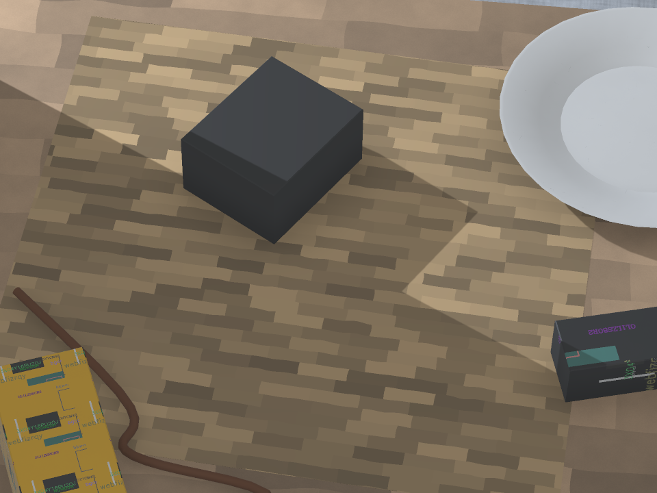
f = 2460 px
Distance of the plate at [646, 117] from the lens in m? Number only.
1.95
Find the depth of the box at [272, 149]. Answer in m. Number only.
1.85
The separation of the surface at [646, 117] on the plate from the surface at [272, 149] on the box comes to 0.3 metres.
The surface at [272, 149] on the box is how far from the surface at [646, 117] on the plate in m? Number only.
0.3
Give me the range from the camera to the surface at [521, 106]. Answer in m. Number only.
1.87
